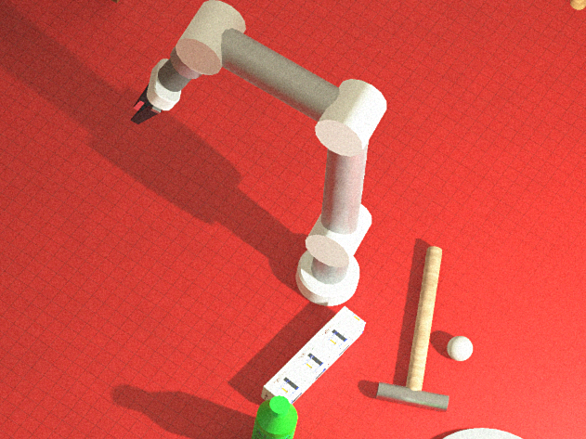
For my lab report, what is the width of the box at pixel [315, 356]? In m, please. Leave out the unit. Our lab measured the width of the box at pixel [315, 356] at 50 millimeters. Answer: 0.05
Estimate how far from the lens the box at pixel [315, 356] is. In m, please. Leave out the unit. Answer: 3.34
